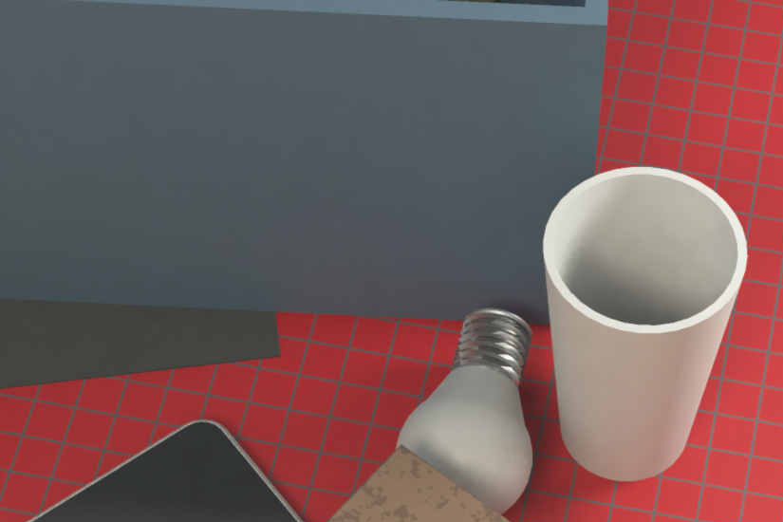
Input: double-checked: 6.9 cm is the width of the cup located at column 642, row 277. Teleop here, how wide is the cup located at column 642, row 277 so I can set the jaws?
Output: 6.9 cm
